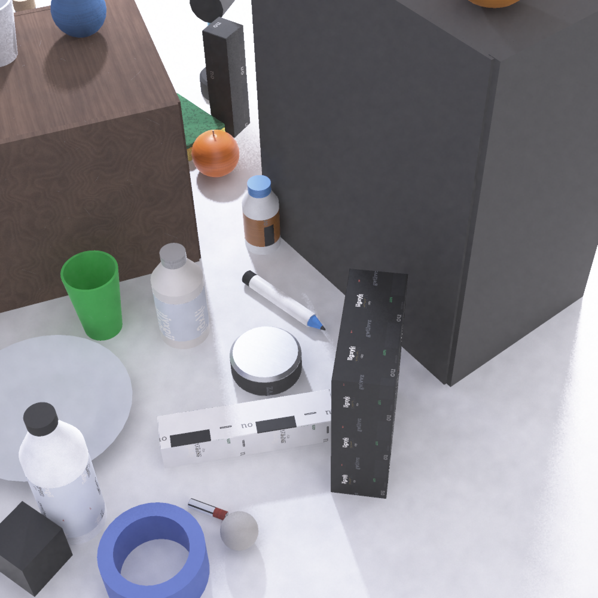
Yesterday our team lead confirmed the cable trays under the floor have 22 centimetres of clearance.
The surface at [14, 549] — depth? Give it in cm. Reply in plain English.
97.5cm, roughly.

